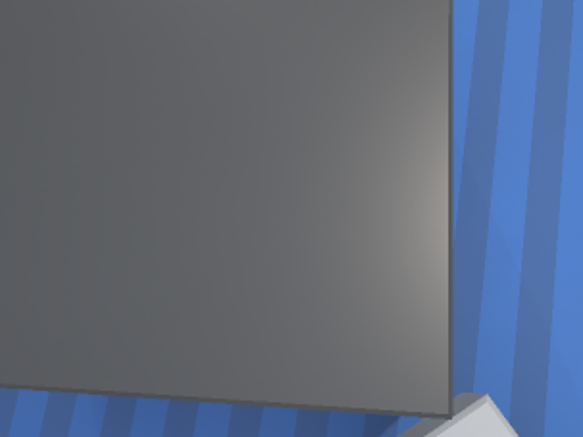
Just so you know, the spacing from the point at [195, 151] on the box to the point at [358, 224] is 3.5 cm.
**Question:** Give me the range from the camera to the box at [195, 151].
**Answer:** Roughly 11.6 cm.

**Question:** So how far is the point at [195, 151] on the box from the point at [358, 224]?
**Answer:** 3.5 cm.

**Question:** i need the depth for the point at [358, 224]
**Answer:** Roughly 10.8 cm.

